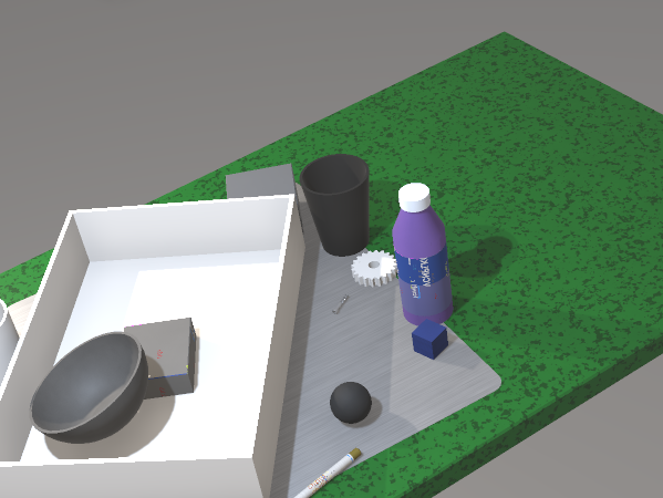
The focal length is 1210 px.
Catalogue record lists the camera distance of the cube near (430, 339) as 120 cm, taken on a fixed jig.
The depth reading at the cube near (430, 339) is 120 cm.
